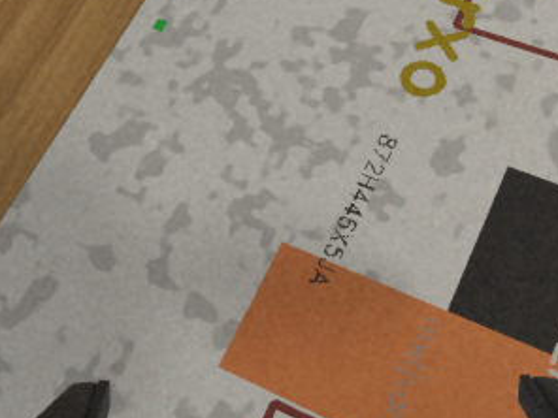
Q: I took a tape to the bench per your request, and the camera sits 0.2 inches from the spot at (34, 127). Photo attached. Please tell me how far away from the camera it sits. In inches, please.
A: I think there's been a mix-up: it looks like 8.7 inches, not 0.2 inches.
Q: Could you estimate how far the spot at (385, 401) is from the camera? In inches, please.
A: 7.2 inches
